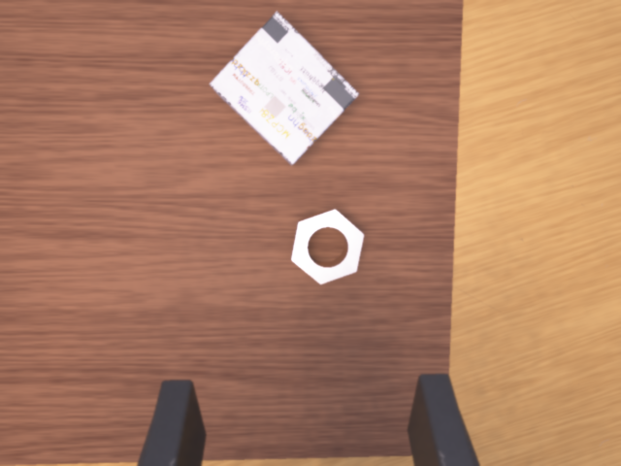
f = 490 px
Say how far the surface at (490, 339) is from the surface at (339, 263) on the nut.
11.8 cm
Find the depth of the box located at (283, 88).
26.3 cm
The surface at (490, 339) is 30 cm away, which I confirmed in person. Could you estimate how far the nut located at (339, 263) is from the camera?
27.1 cm
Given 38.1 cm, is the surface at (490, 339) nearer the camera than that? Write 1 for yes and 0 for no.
1
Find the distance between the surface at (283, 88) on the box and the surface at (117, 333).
16.8 cm
